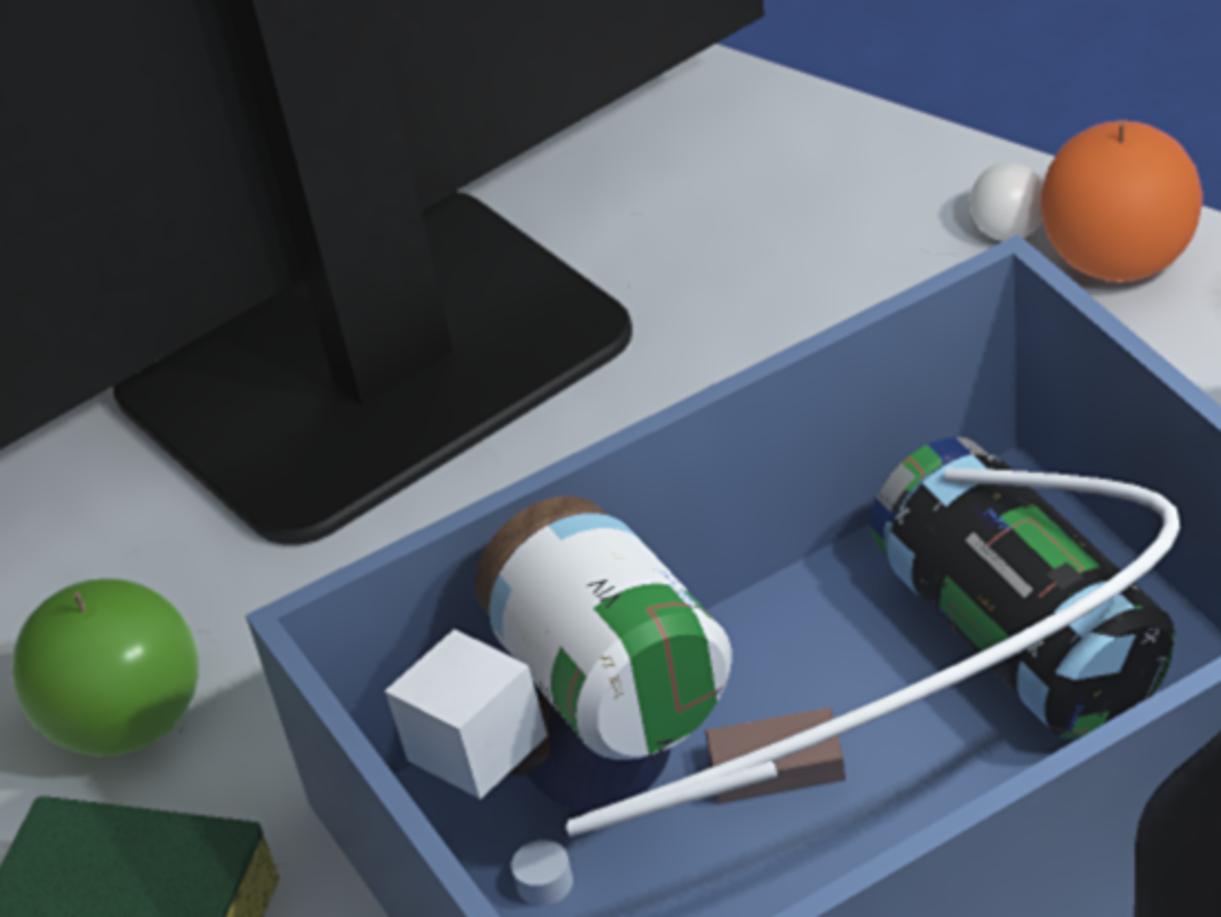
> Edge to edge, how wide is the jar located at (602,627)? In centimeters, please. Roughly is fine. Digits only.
7
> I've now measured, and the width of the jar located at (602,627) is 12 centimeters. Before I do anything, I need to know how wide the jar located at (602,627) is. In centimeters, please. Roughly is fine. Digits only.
12
